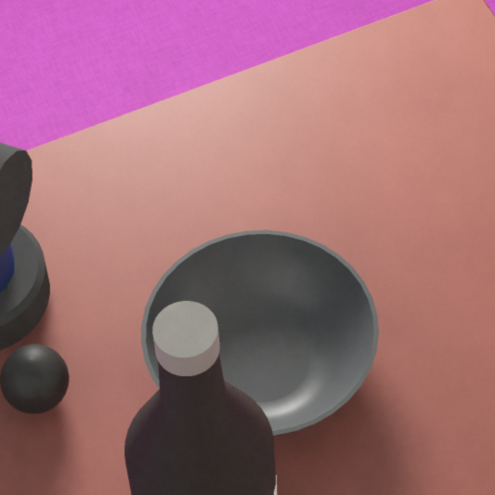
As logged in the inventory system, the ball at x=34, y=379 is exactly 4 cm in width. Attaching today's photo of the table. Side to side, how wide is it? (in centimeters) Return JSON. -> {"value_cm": 4}
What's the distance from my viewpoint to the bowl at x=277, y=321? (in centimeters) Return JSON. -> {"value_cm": 114.3}
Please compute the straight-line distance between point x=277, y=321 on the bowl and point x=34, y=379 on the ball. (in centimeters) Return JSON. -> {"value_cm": 15.6}
